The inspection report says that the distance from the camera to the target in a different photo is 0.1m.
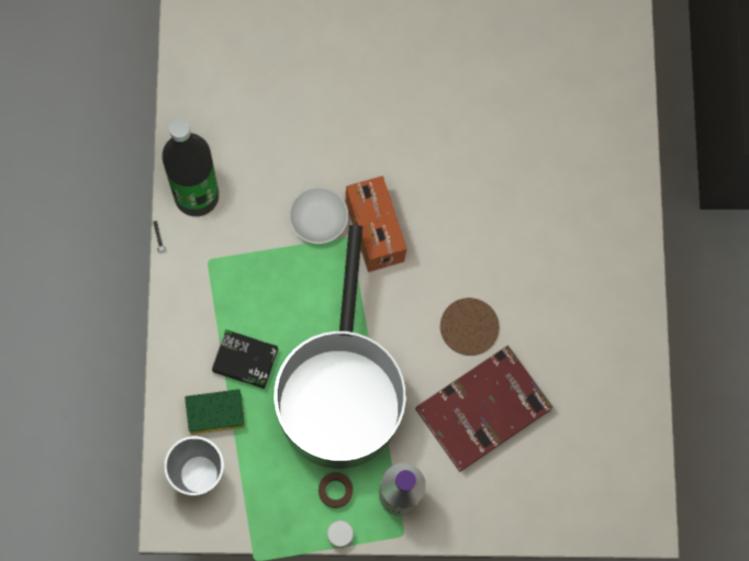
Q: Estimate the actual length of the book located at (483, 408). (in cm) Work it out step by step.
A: Distance: about 225.8 cm
Edges: (437, 439), (530, 376)
Span in the image = sqrt((530 - 437)^2 + (439 - 376)^2) = 112 px
Focal length: about 1430 px
Real span = distance * span in the image / focal length = 225.8 * 112 / 1430 = 17.7 cm
